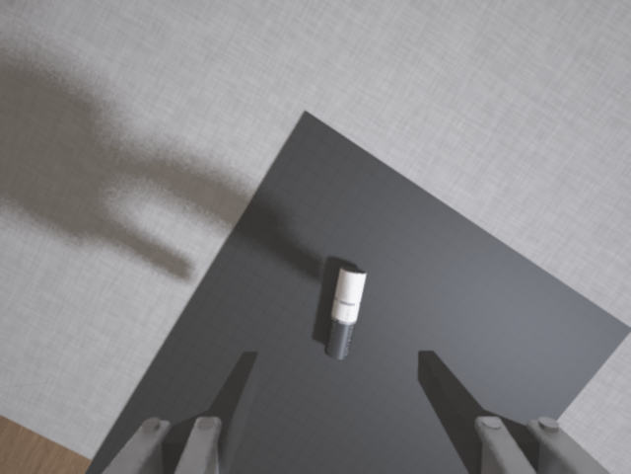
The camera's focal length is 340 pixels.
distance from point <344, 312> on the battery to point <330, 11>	15.8 centimetres
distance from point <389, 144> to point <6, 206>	21.8 centimetres
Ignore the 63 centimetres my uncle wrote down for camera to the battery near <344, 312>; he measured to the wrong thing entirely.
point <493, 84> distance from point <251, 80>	12.8 centimetres
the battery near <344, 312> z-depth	18.3 centimetres
